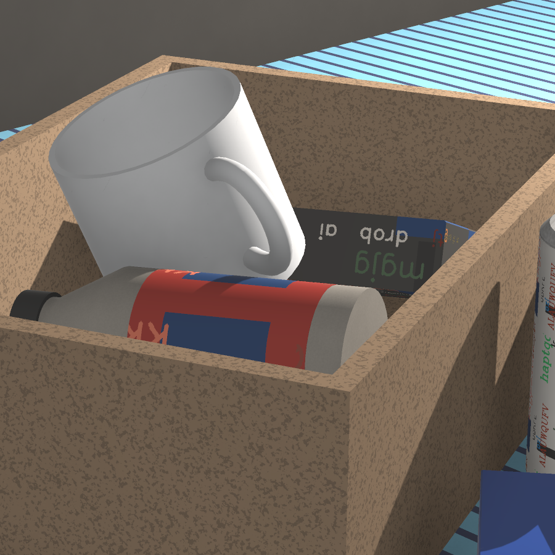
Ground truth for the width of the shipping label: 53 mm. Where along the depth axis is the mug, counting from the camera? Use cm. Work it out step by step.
Physical size ≈ 8.8 cm
Edges: (83, 234), (270, 156)
Apparent size = √((270 − 83)² + (234 − 156)²) = 203 px
Focal length ≈ 2070 px
Depth = focal length × physical size / apparent size = 2070 × 8.8 / 203 = 89.7 cm
